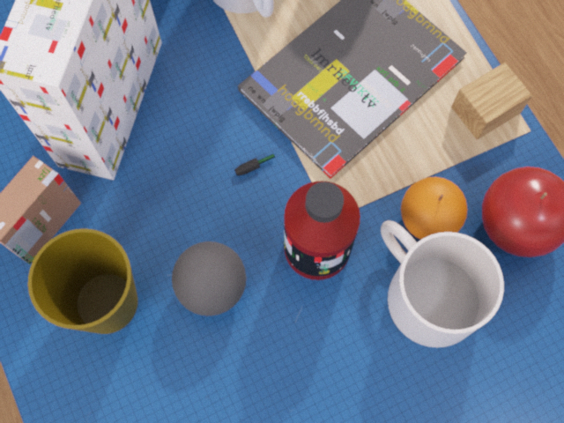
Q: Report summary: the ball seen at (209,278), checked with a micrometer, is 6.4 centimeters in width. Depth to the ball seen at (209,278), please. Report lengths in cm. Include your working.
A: Physical size = 6.4 cm (as stated)
Endpoints: (183, 252), (235, 304)
Size in pixels = √((235 - 183)² + (304 - 252)²) = 74 px
Focal length ≈ 750 px
Depth = focal length · physical size / size in pixels = 750 · 6.4 / 74 = 64.9 cm
